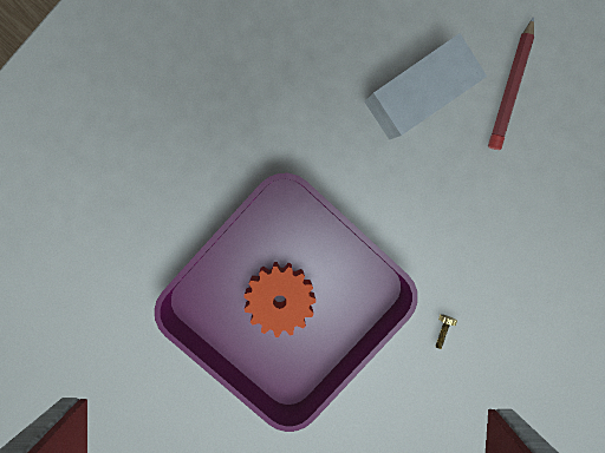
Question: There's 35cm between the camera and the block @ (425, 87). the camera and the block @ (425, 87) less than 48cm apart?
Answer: Yep

